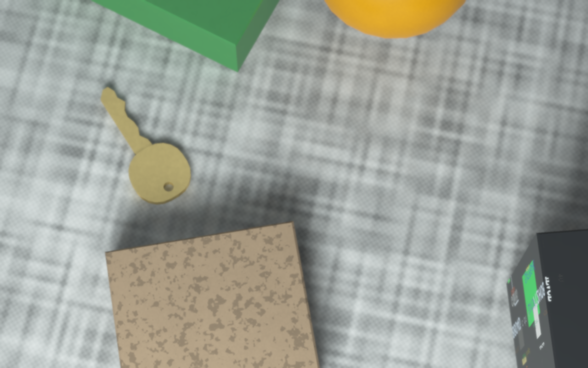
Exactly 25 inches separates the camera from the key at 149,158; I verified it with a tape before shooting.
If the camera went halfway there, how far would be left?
12.5 inches

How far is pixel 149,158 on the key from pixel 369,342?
5 inches

